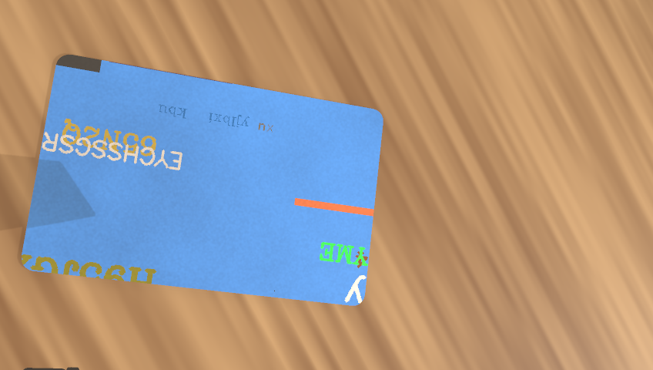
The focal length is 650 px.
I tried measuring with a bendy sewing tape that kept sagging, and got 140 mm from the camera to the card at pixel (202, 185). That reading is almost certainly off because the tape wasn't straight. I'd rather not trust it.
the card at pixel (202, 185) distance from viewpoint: 168 mm
